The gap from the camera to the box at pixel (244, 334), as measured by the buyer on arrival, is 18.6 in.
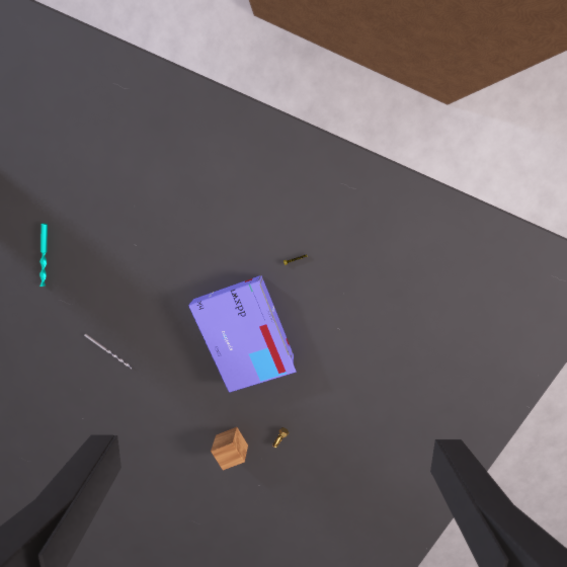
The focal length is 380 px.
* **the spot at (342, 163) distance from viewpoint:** 17.1 in
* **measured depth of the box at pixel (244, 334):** 18.6 in
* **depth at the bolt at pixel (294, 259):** 18.3 in
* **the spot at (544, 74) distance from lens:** 57.1 in
